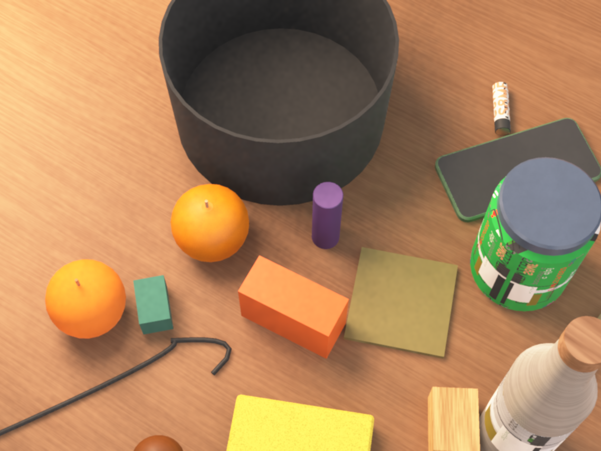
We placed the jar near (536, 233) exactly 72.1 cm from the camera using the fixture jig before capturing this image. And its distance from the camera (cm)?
72.1 cm
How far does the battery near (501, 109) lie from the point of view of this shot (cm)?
about 89.5 cm
